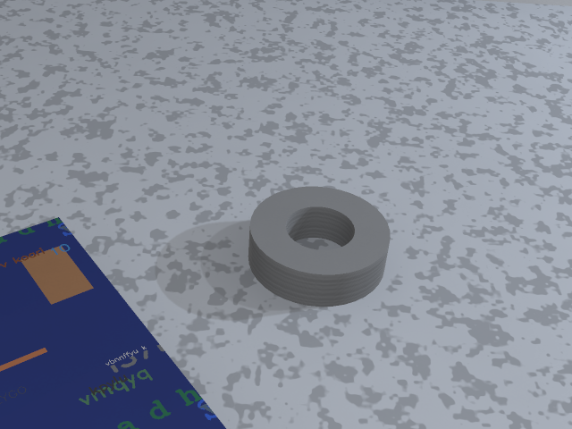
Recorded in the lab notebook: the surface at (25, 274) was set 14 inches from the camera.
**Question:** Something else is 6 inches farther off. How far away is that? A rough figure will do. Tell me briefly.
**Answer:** Going by the figure you gave, it's 20 inches.

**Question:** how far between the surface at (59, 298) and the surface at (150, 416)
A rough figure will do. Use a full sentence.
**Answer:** The direct distance between the surface at (59, 298) and the surface at (150, 416) works out to 3 inches.

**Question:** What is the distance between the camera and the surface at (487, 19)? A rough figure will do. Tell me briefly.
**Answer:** The surface at (487, 19) sits 25 inches from the camera.

